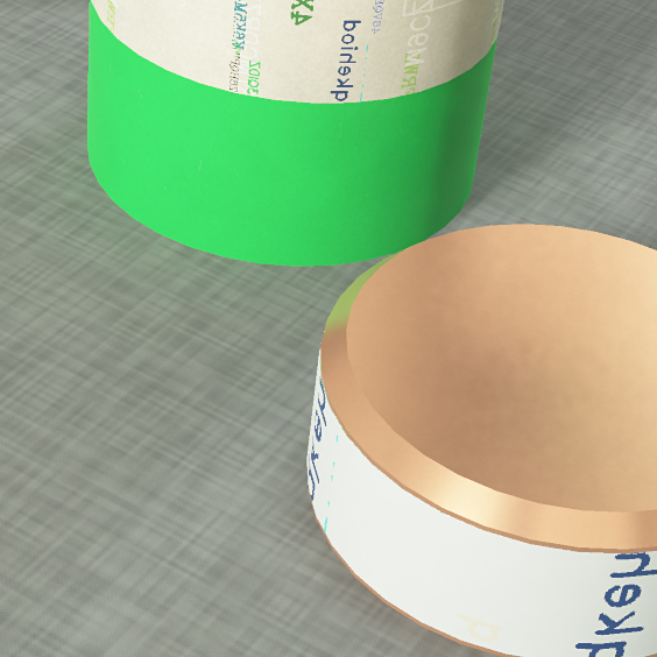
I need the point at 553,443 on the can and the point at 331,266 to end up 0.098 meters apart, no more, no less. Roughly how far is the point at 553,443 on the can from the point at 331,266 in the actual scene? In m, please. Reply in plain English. Around 0.103 meters.
